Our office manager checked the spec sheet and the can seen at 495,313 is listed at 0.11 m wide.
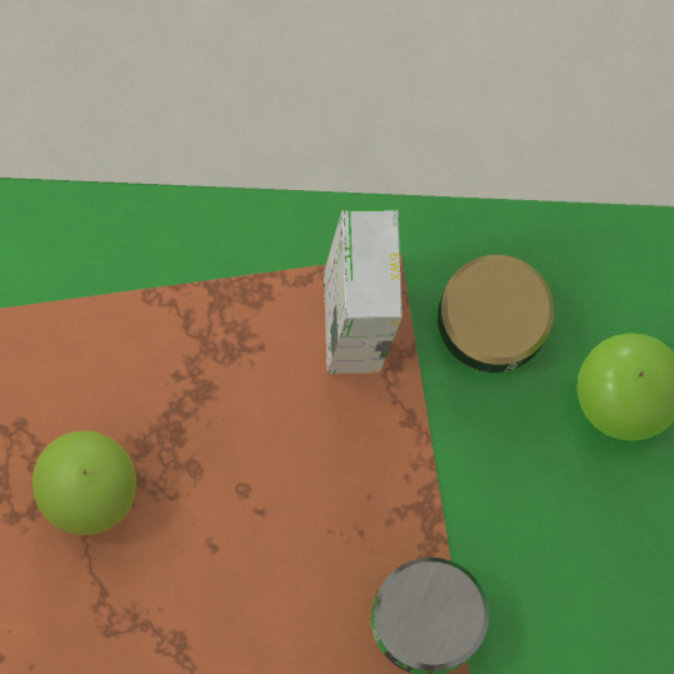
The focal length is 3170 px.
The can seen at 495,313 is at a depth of 3.14 m.
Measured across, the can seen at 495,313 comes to 0.11 m.
